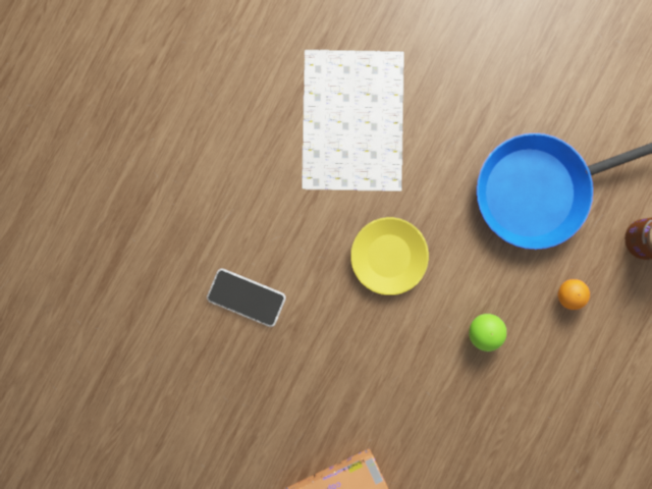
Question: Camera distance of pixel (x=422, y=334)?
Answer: It's 1.64 m away.

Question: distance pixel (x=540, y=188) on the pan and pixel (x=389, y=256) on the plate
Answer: ~0.35 m

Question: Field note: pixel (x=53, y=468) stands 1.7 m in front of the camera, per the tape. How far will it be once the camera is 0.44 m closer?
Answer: That would be 1.26 m.

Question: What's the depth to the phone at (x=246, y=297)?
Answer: 1.71 m from the camera.

